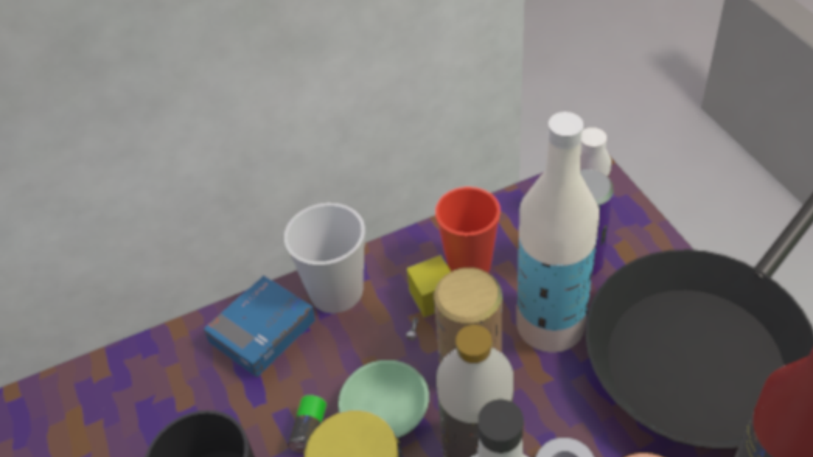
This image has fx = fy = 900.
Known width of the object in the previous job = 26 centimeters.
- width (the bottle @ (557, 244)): 7.3 centimeters
